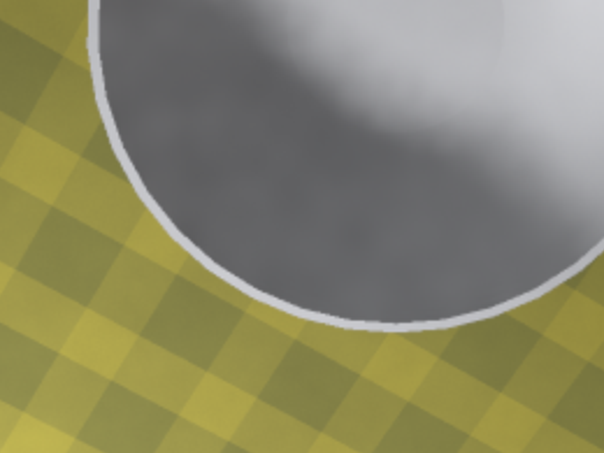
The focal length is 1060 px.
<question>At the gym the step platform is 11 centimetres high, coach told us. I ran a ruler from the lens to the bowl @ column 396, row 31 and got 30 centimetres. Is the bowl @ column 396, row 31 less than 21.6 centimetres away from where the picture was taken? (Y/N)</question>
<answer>N.</answer>
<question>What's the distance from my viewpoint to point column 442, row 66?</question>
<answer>The z-distance from the camera to point column 442, row 66 is 30.2 centimetres.</answer>
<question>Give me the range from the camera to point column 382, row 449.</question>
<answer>Seen from the camera, point column 382, row 449 lies at a depth of 34.9 centimetres.</answer>
